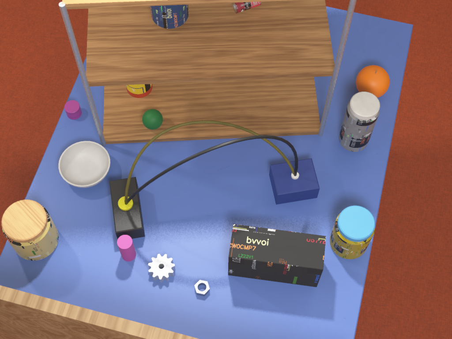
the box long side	0.17 m
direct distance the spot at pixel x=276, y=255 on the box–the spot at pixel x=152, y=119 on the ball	0.4 m
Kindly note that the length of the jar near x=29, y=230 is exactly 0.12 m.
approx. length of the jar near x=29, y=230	0.12 m
